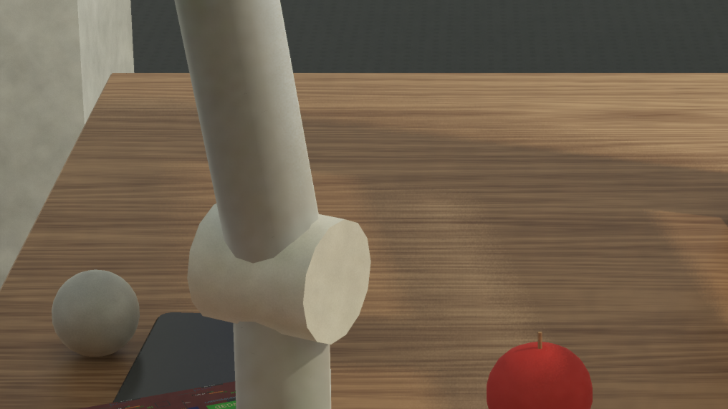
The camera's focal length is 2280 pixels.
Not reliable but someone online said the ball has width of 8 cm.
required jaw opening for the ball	6 cm
